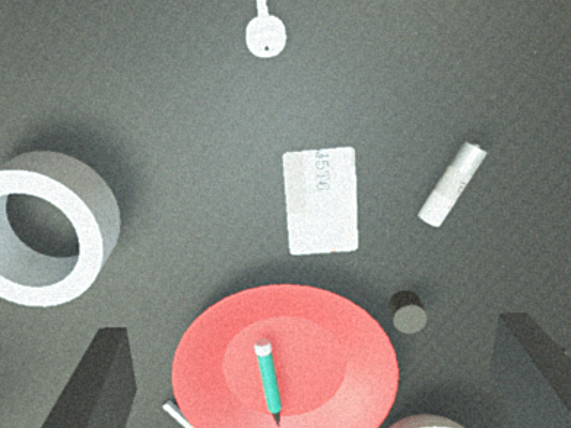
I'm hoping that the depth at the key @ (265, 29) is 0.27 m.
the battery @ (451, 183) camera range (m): 0.393
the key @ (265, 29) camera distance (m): 0.361
